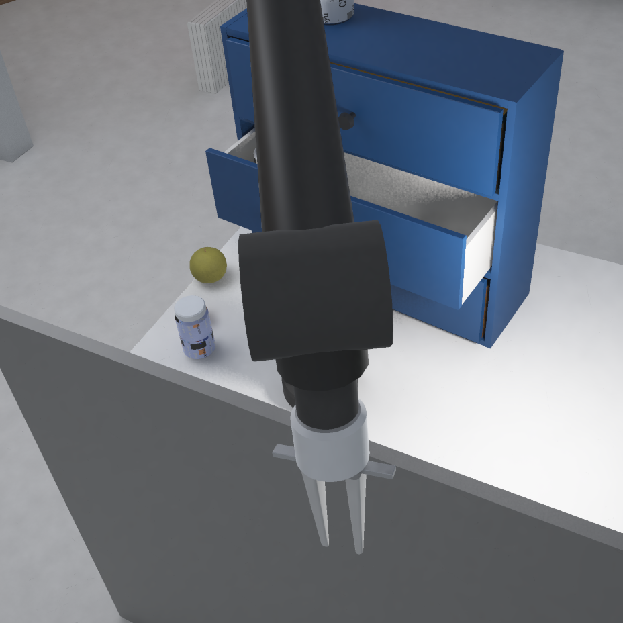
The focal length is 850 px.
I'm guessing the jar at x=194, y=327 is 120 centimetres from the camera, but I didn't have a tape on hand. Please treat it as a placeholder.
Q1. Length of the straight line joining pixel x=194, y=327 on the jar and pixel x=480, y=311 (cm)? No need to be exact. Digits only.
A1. 50

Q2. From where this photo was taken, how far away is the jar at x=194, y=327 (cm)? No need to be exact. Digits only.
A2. 150

